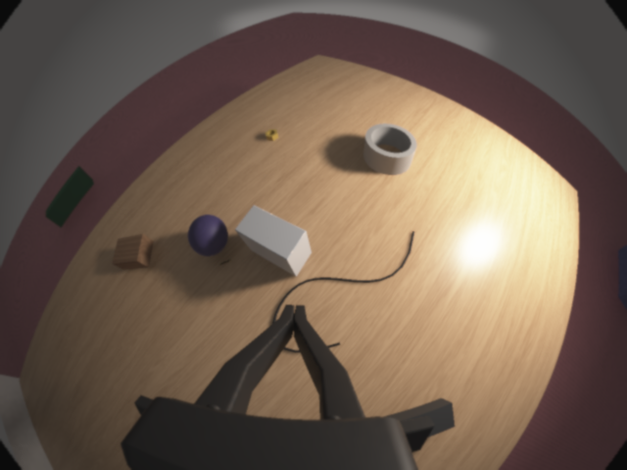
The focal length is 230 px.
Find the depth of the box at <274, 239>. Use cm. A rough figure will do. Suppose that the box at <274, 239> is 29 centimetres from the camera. 29 centimetres.
